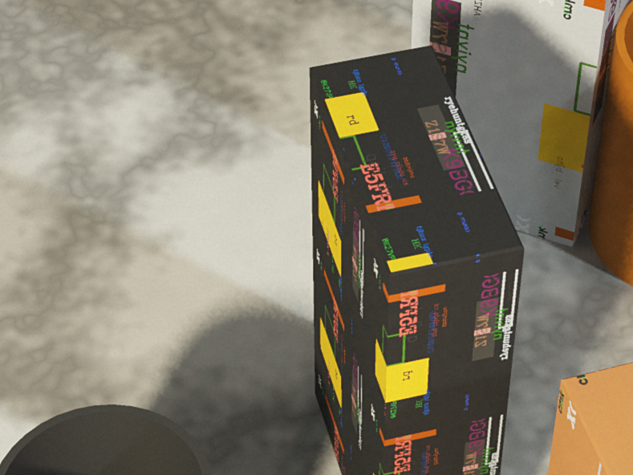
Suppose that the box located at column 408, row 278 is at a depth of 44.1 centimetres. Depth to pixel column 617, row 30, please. 57.9 centimetres
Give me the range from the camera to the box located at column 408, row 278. 44.1 centimetres
